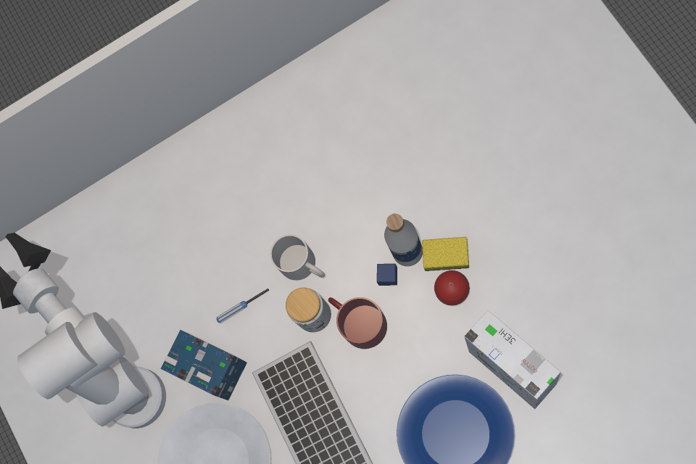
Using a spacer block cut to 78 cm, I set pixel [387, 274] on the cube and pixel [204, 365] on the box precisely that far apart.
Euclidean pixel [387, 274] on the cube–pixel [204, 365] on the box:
78 cm
